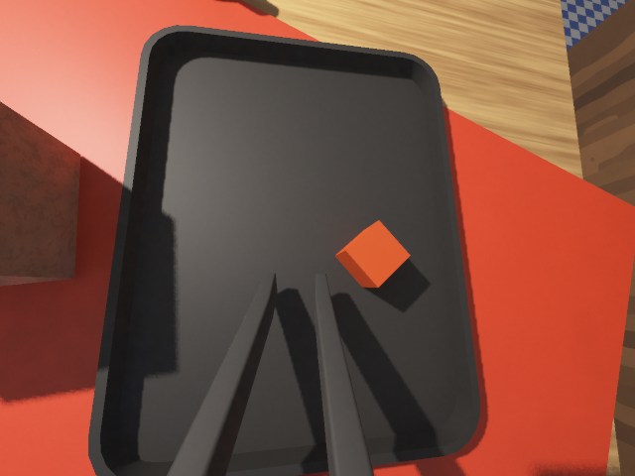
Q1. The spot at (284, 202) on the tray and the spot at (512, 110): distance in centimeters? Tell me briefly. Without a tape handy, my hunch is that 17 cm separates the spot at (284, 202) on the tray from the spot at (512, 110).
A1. Looks like 19.9 cm.

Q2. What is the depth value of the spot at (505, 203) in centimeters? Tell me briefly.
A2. I'd say 17.7 cm.

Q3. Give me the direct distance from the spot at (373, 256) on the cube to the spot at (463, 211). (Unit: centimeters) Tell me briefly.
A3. Estimated: 8.9 cm.

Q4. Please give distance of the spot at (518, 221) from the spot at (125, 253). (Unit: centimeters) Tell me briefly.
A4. 24.4 cm or so.

